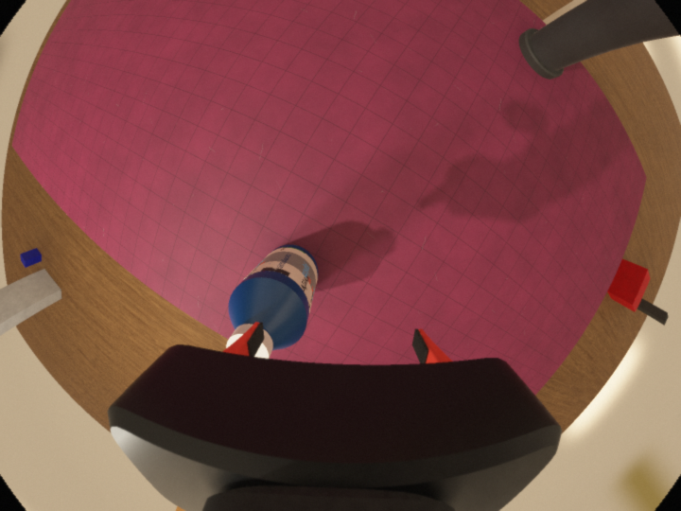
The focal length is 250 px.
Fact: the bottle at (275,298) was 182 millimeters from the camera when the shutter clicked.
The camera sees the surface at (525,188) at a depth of 283 millimeters.
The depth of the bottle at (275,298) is 182 millimeters.
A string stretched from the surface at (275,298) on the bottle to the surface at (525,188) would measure 352 millimeters.
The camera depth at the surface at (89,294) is 1374 millimeters.
